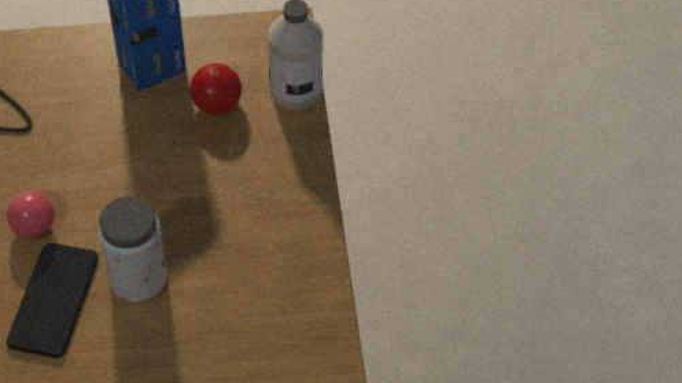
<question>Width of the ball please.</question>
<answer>0.05m</answer>
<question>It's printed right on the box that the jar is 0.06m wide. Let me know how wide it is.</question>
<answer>Based on your figure, 0.06m.</answer>
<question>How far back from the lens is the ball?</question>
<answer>That's 1.33m.</answer>
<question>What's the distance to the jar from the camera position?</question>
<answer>1.24m.</answer>
